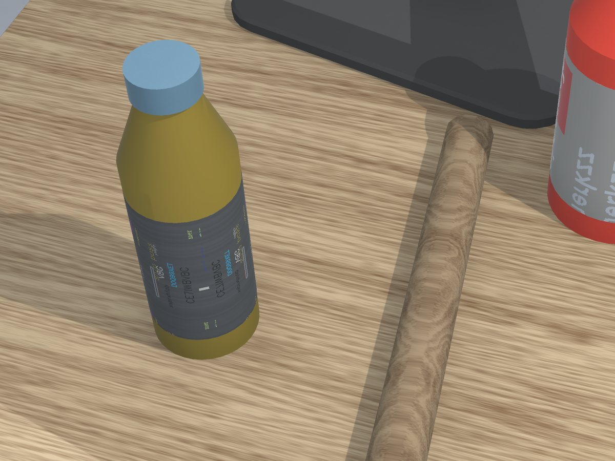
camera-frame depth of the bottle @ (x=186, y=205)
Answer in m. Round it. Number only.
0.49
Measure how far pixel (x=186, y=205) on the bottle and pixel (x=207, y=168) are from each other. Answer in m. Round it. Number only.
0.02
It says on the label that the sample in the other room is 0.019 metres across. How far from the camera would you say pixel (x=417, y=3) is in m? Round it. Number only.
0.73
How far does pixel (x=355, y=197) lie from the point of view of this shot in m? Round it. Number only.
0.63
